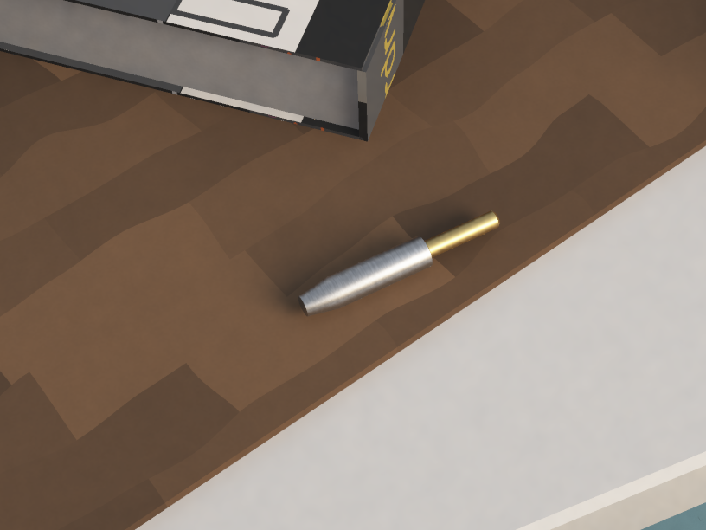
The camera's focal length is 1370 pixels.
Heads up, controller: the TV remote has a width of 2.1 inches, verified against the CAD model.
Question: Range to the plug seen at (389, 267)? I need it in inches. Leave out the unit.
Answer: 11.4

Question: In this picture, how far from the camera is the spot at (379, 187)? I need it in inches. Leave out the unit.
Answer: 12.1

